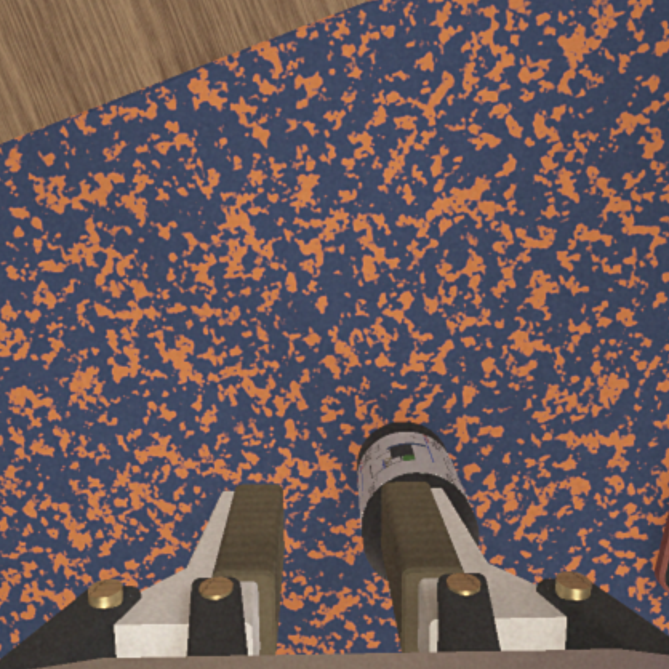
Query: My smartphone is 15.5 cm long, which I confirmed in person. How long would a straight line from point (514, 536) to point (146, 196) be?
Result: 24.6 cm
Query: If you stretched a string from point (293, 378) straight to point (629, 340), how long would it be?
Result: 16.1 cm
